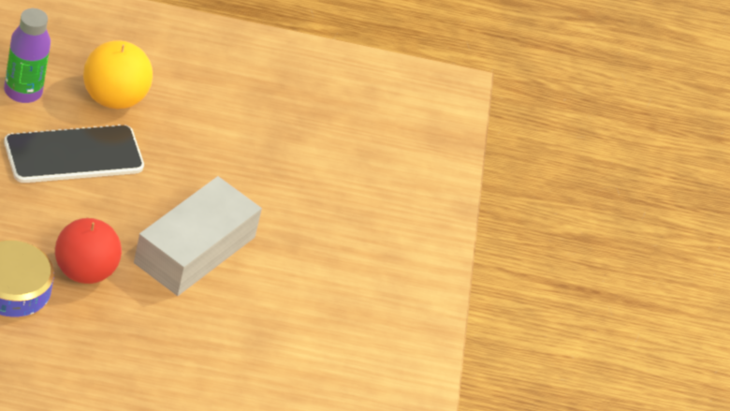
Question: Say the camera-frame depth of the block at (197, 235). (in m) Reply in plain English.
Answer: Its depth is about 3.24 m.

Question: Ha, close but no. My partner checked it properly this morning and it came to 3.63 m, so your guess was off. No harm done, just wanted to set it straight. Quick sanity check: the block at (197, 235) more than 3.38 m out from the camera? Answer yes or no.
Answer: Yes.

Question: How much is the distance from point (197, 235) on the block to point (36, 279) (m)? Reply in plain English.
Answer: I get 0.21 m.

